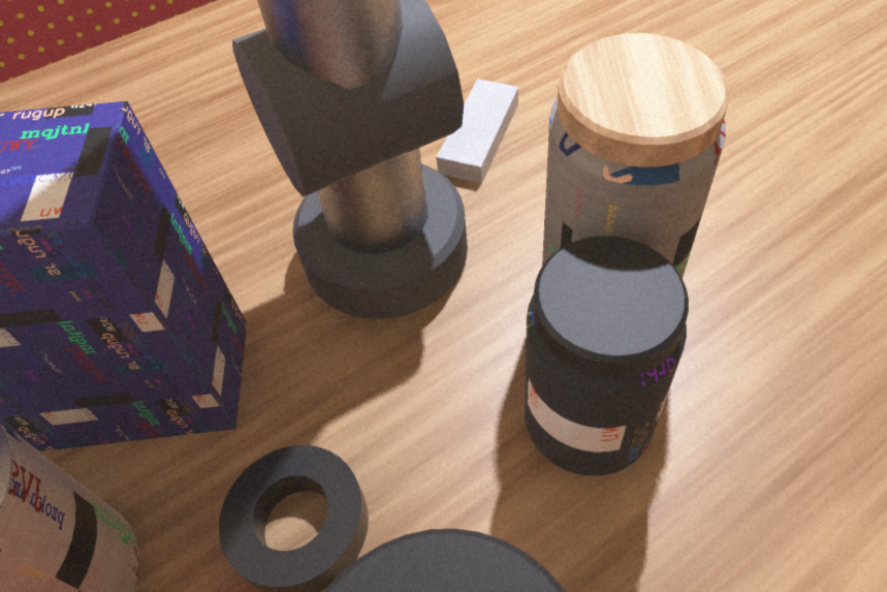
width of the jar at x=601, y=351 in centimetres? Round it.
6 centimetres

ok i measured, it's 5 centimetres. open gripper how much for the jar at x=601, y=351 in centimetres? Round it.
5 centimetres

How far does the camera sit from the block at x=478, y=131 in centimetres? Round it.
40 centimetres

